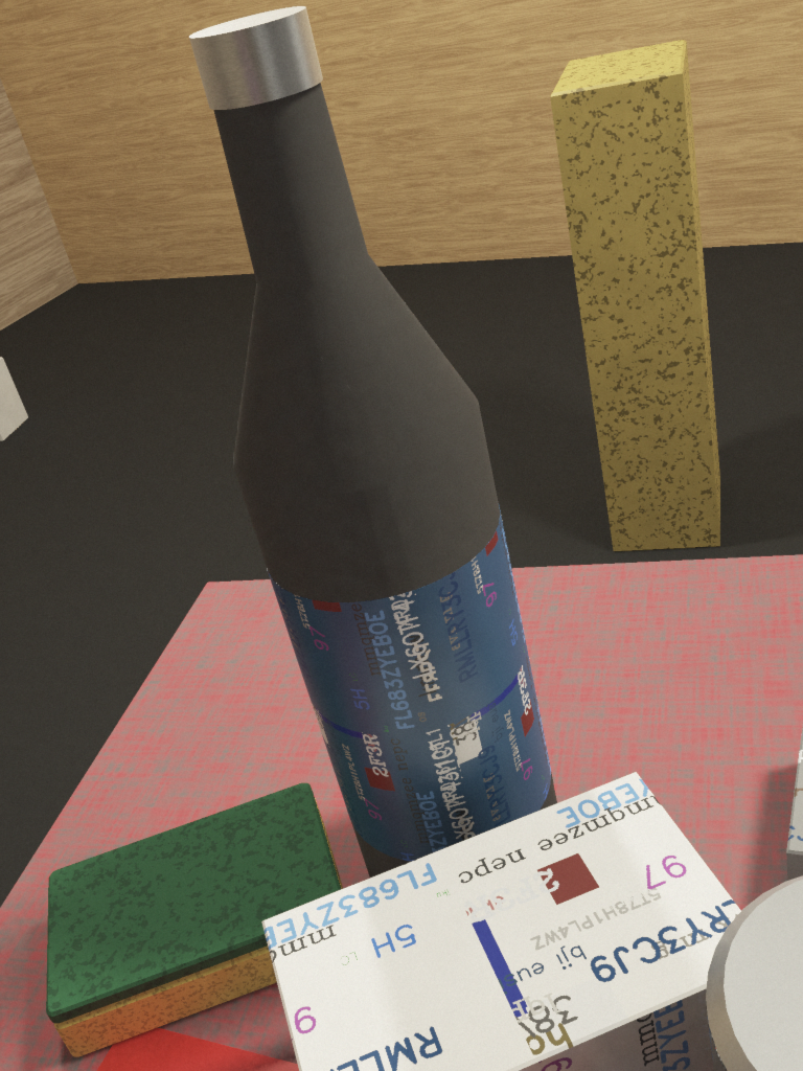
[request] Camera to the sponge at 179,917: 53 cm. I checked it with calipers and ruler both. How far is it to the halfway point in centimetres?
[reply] 26.5 cm
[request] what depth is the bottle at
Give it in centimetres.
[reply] 40 cm
